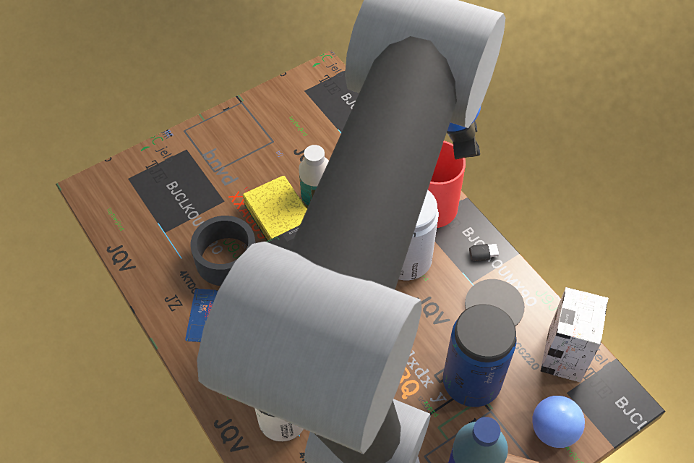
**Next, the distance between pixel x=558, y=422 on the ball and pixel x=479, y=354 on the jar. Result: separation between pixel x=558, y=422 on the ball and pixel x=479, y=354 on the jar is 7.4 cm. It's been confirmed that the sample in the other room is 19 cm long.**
7.4 cm

